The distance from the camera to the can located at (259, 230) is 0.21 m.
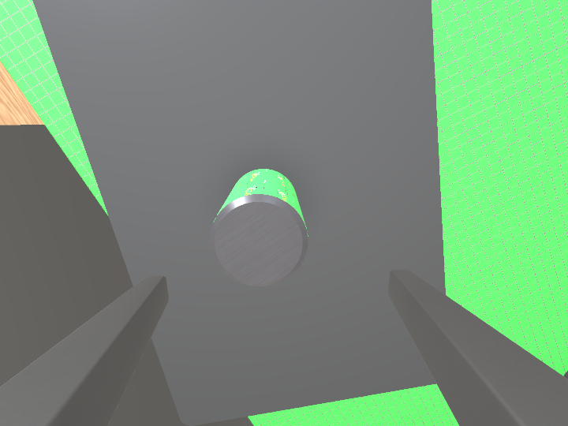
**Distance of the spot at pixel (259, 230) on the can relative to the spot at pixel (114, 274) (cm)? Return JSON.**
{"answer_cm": 79}

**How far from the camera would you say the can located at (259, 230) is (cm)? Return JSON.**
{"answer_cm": 21}

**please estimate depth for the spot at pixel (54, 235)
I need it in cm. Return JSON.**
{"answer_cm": 72.6}

